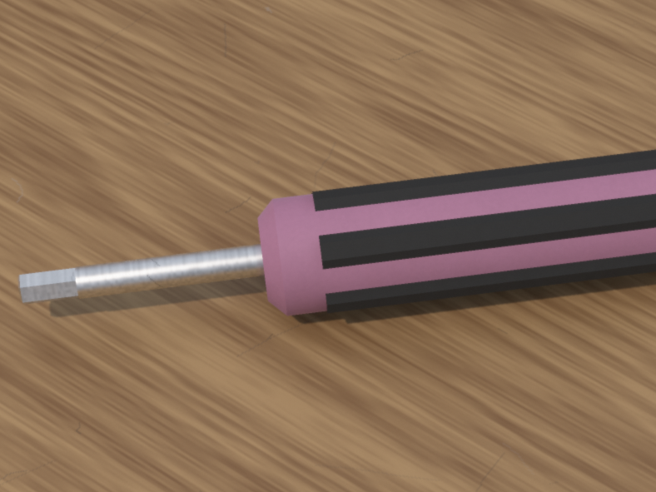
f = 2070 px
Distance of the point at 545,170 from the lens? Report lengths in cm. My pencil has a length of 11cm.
36cm
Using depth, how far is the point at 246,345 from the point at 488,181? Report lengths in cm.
5cm
